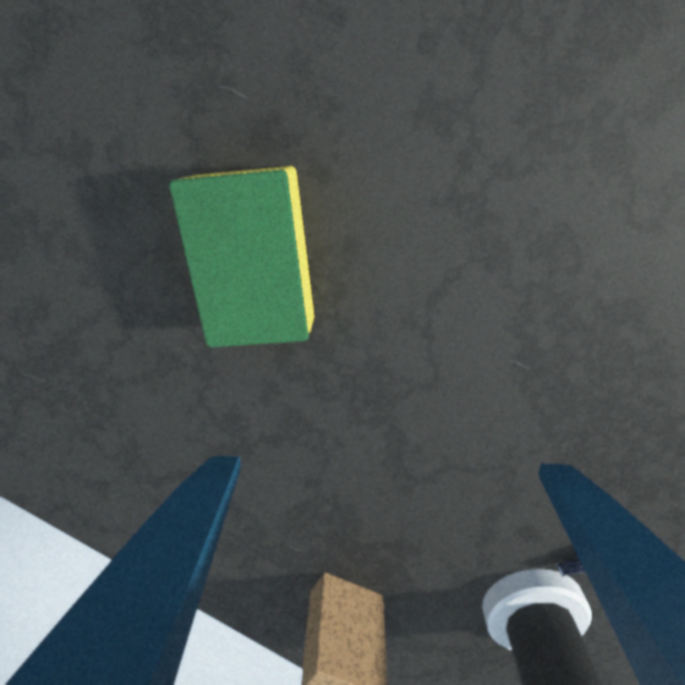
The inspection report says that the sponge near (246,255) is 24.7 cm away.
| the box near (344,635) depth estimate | 35.9 cm. |
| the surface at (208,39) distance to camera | 23.7 cm. |
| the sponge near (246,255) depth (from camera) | 24.7 cm. |
